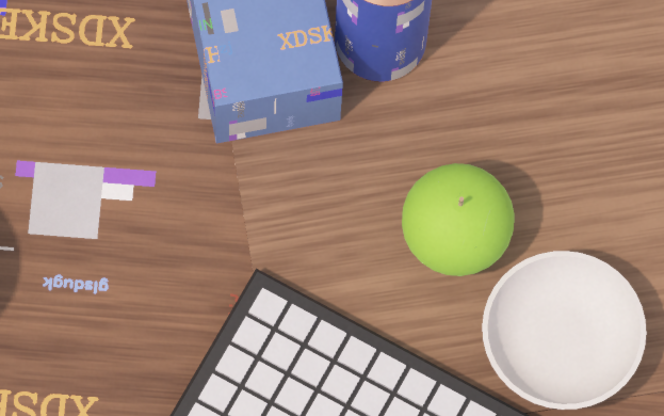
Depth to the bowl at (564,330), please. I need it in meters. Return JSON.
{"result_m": 2.2}
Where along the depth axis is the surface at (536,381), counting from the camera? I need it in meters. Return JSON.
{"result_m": 2.19}
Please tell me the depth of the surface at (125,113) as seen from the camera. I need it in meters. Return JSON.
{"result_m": 2.24}
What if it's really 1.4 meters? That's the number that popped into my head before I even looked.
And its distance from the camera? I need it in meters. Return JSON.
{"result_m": 2.24}
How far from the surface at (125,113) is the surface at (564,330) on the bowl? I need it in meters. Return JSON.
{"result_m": 0.28}
